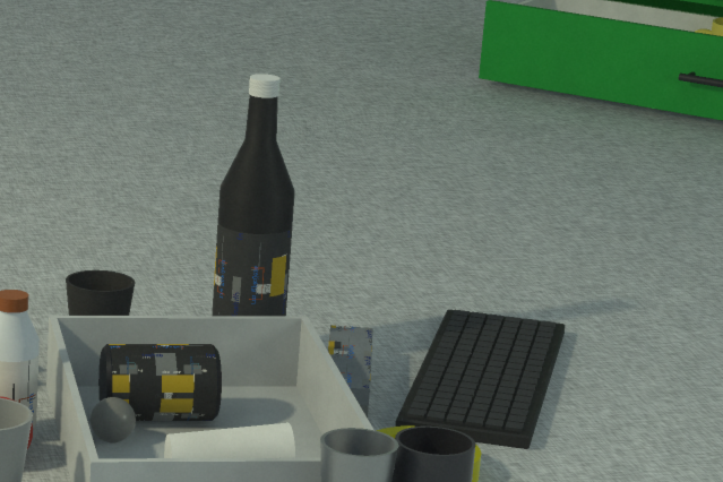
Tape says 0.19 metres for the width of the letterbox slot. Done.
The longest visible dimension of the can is 0.12 metres.
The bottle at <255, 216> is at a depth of 2.42 metres.
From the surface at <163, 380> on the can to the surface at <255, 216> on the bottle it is 0.23 metres.
